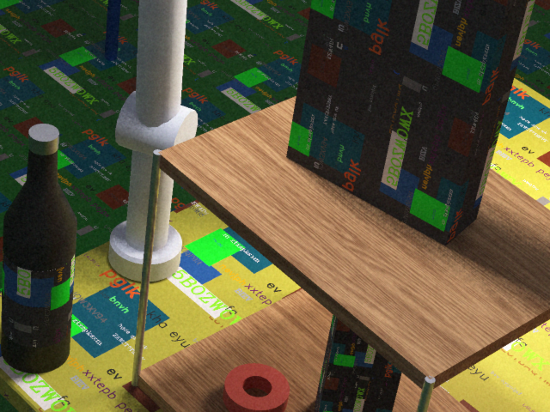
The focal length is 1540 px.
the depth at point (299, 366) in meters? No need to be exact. about 1.7 meters
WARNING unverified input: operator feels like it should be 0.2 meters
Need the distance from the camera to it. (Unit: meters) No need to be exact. about 1.7 meters
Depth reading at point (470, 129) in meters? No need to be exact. about 1.4 meters
